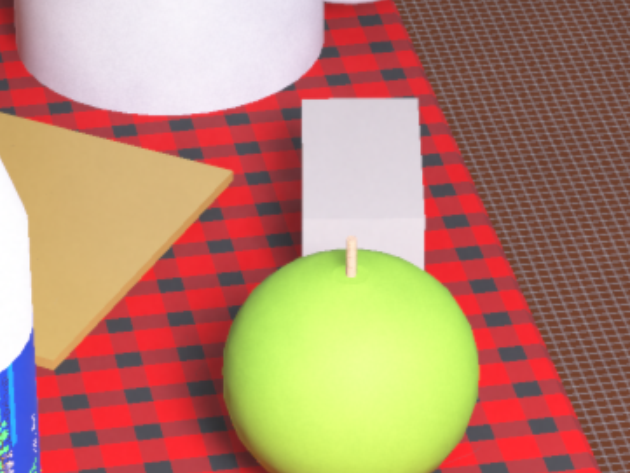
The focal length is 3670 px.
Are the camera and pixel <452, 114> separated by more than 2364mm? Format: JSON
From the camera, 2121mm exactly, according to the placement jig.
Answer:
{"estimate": false}
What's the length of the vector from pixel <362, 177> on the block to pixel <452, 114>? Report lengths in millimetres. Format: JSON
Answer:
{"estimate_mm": 1379}
